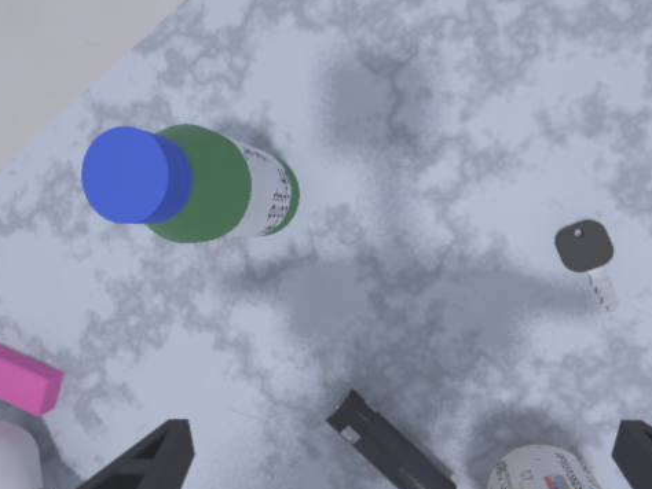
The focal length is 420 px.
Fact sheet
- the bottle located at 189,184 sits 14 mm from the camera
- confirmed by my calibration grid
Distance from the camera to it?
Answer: It looks closer to 14 cm, so I'd double-check that 14 mm.
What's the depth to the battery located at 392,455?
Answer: 20.5 cm.
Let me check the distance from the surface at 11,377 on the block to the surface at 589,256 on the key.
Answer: 32.8 cm.
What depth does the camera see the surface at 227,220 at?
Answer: 16 cm.
